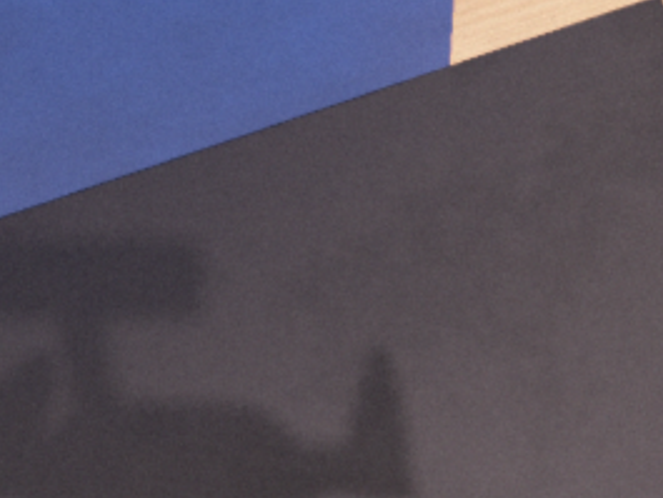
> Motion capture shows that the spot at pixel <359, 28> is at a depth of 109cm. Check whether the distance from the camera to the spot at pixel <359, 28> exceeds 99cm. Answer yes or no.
yes
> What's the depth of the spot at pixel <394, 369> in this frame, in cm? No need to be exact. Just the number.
52
